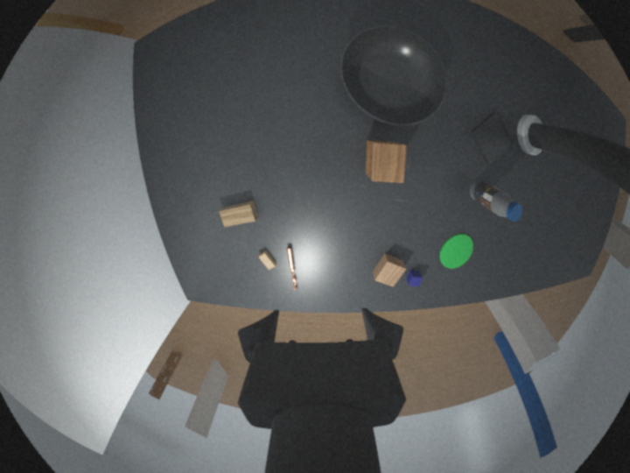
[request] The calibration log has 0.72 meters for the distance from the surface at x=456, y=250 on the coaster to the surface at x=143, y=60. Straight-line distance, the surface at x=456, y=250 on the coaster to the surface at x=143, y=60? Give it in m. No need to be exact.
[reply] Measured in 3D, the distance from the surface at x=456, y=250 on the coaster to the surface at x=143, y=60 is 0.72 meters.
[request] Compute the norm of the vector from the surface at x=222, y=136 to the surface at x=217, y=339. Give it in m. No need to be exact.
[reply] The distance from the surface at x=222, y=136 to the surface at x=217, y=339 is 1.93 meters.
